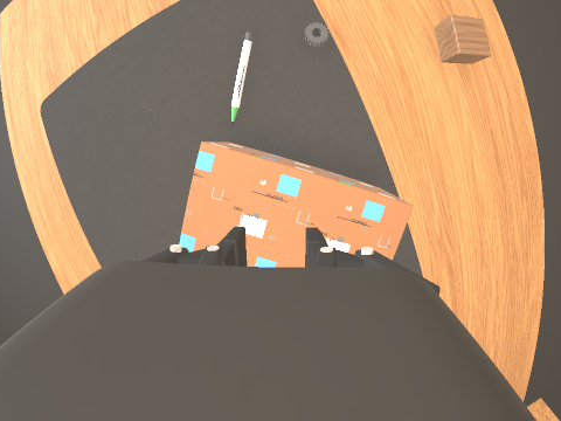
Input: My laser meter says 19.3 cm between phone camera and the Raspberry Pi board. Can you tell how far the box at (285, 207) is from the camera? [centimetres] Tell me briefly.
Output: Looks like 19 cm.
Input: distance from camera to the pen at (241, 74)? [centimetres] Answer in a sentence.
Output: It's about 24.7 cm away.
